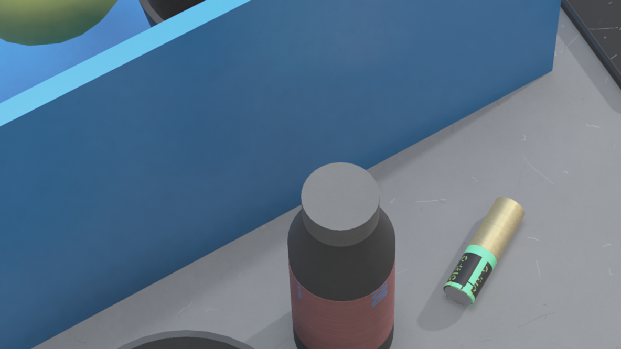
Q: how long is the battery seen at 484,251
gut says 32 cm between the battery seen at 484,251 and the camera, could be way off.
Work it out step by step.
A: Depth: about 99.2 cm
Edge pixels: (454, 301), (514, 200)
Apparent span = sqrt((514 - 454)^2 + (301 - 200)^2) = 117 px
Focal length: about 2310 px
Actual span = depth * apparent span / focal length = 99.2 * 117 / 2310 = 5.0 cm
